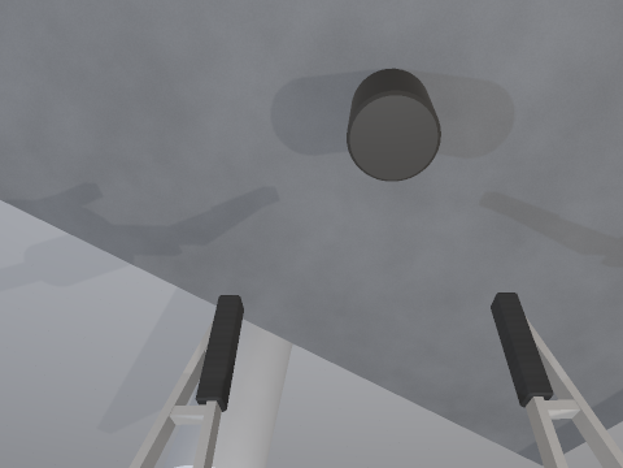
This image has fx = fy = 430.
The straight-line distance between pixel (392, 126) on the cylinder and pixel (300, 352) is 109.4 cm.
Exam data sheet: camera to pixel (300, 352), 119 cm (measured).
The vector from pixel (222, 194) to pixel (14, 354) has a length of 142.1 cm.
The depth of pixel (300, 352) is 119 cm.
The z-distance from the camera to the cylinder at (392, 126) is 16.3 cm.
